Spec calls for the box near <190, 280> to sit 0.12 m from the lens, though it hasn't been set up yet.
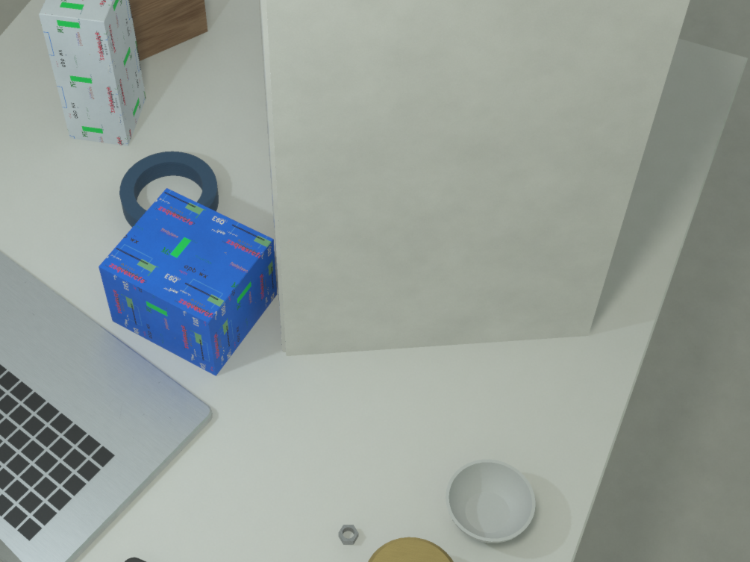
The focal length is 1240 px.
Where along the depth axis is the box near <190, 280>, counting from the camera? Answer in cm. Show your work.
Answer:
Physical size ≈ 16.4 cm
Endpoints: (120, 241), (260, 316)
Size in the image = √((260 − 120)² + (316 − 241)²) = 159 px
Distance from the camera = focal length × physical size / size in the image = 1240 × 16.4 / 159 = 127.9 cm
